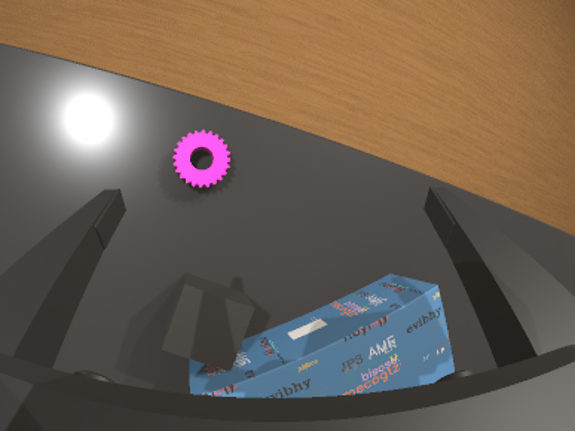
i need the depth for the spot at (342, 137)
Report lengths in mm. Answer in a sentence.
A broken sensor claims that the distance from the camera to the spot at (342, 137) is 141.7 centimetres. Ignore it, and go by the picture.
Seen from the camera, the spot at (342, 137) lies at a depth of 1201 millimeters.
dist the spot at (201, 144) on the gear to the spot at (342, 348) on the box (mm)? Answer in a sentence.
The distance from the spot at (201, 144) on the gear to the spot at (342, 348) on the box is 138 millimeters.
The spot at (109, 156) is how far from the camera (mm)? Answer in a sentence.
The distance from the camera to the spot at (109, 156) is 190 millimeters.
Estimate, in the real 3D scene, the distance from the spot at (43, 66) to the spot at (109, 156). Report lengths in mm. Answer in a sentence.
The direct distance between the spot at (43, 66) and the spot at (109, 156) works out to 83 millimeters.
